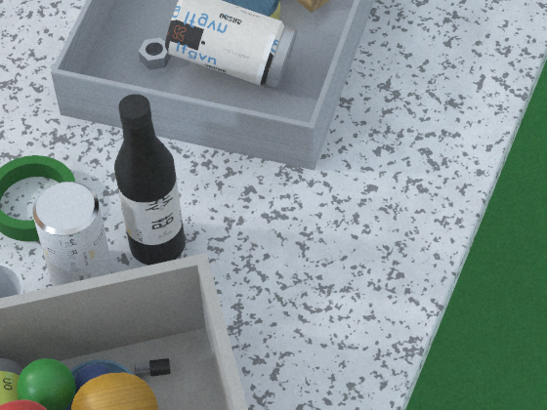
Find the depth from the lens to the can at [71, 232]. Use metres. 1.57 m.
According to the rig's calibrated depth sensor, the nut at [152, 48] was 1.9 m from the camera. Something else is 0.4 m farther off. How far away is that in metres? 2.3 m.
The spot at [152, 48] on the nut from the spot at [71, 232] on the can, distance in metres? 0.37 m.
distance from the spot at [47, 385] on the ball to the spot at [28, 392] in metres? 0.02 m.
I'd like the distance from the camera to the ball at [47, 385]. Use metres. 1.55 m.
